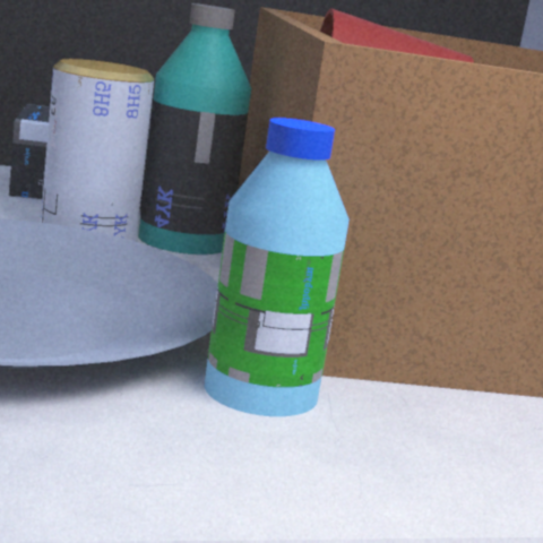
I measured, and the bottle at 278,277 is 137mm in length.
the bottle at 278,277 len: 137mm
